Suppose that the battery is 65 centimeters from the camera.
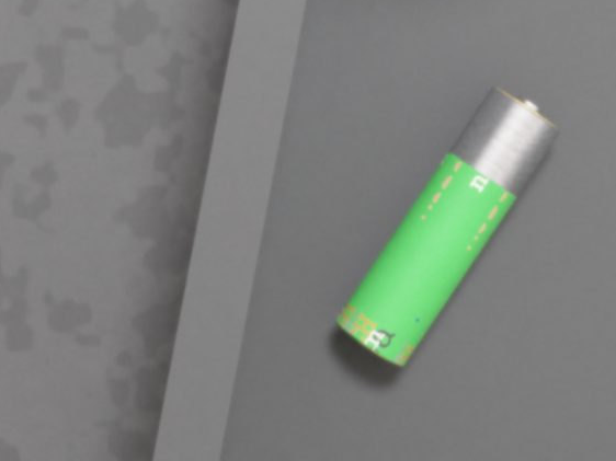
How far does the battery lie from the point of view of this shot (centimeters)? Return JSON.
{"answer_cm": 65}
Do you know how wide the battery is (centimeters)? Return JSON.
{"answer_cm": 1.6}
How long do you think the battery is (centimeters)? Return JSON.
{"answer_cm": 5.9}
